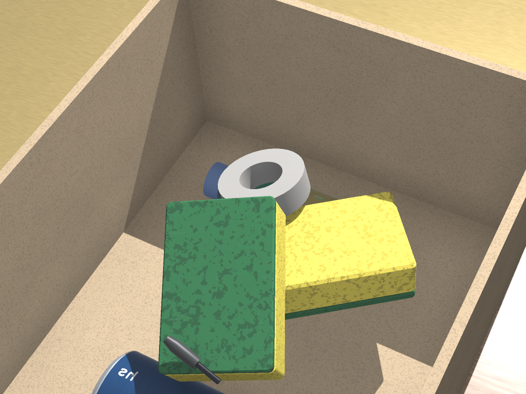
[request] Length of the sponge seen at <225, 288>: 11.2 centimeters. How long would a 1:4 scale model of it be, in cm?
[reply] 2.8 centimeters
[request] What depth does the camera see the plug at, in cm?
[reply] approx. 55.3 centimeters
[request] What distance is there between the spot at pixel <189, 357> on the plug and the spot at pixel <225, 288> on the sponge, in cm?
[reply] approx. 4.7 centimeters
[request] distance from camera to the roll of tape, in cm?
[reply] approx. 66.9 centimeters
